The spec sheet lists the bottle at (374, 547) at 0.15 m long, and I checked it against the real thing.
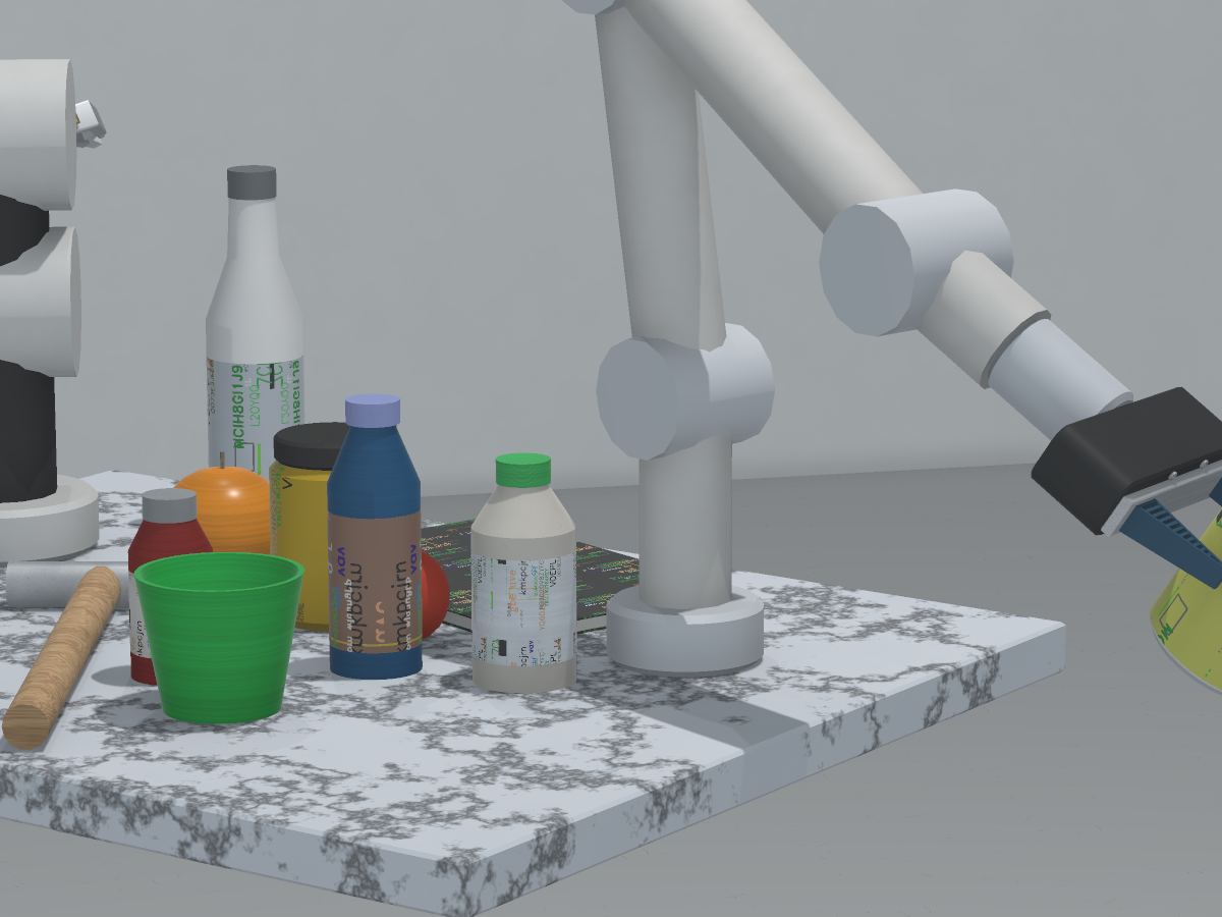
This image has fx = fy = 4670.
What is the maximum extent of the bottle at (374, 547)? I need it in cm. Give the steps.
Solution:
Real span ≈ 15.0 cm (your figure)
So the length is 15.0 cm.
